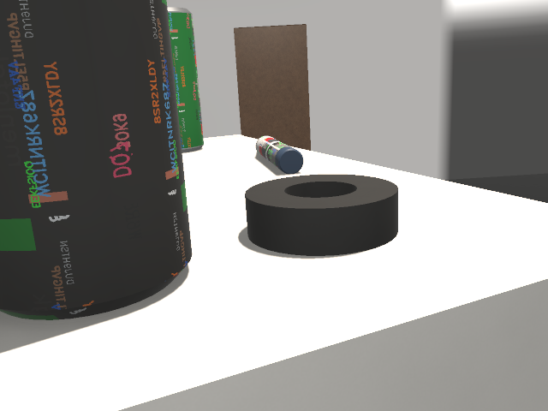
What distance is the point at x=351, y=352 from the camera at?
134mm or so.
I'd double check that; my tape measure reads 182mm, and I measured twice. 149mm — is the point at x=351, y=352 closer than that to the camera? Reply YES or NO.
NO
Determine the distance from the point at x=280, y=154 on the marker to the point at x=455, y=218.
I get 204mm.
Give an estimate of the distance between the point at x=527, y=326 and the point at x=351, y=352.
93mm
